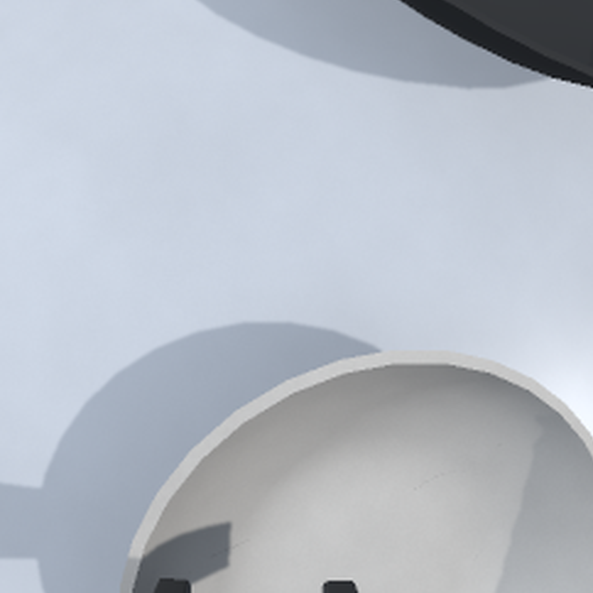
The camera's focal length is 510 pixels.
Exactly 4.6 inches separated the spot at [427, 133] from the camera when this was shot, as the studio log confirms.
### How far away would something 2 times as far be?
9.2 inches

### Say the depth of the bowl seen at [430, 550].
4.1 inches

